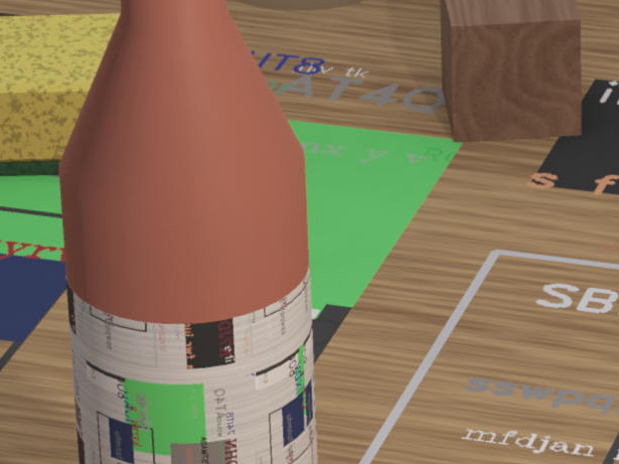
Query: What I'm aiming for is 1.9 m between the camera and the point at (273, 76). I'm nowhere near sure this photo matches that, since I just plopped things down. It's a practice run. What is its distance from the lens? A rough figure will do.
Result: 1.7 m
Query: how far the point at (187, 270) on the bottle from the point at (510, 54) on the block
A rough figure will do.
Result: 0.5 m
